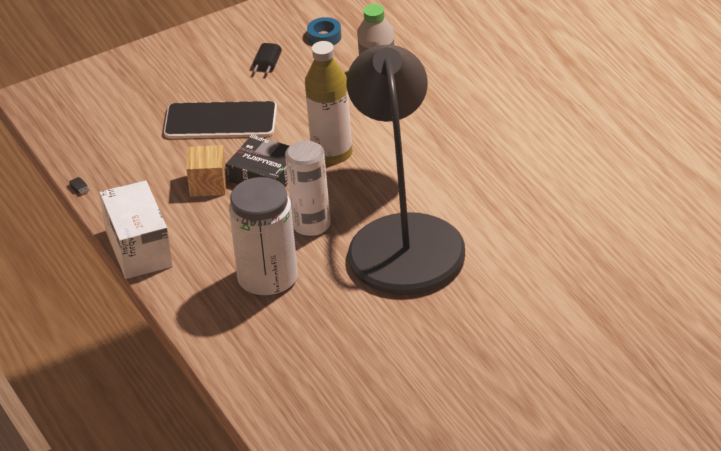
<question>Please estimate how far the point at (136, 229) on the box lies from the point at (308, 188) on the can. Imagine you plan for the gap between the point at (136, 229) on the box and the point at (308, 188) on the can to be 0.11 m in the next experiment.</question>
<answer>0.24 m</answer>
